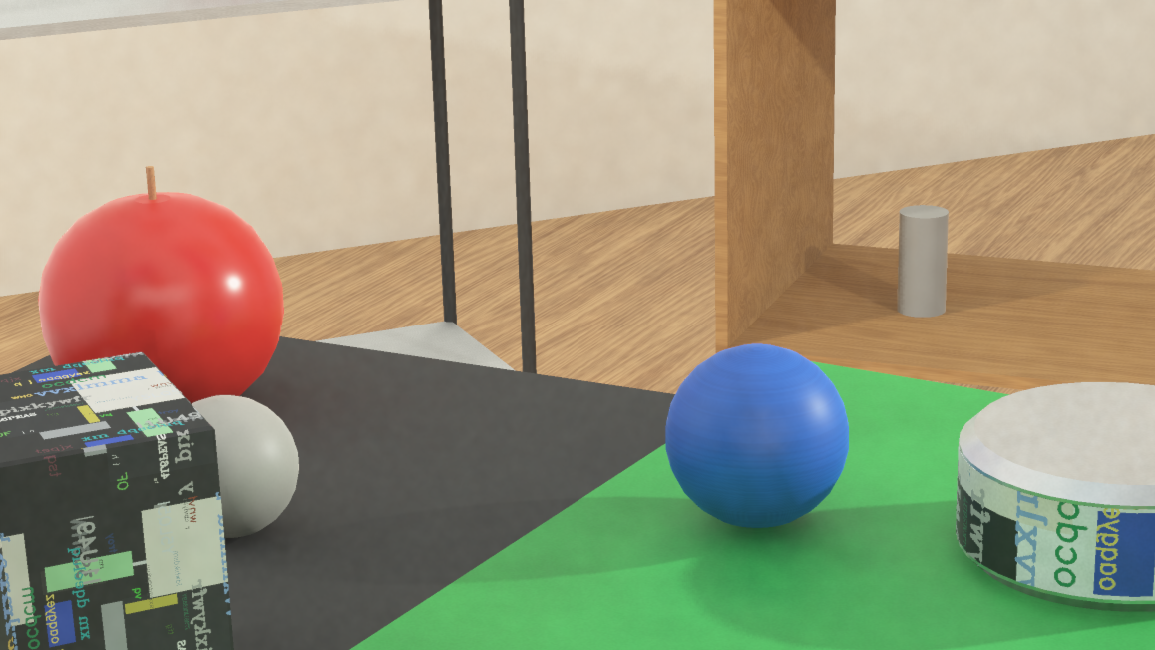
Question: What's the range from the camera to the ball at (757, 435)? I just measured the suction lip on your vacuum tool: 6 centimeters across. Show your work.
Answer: Actual size ≈ 5.0 cm
Edges: (665, 436), (848, 436)
Size in the image = 848 − 665 = 183 px
Focal length ≈ 2350 px
Distance = focal length × actual size / size in the image = 2350 × 5.0 / 183 = 64.2 cm
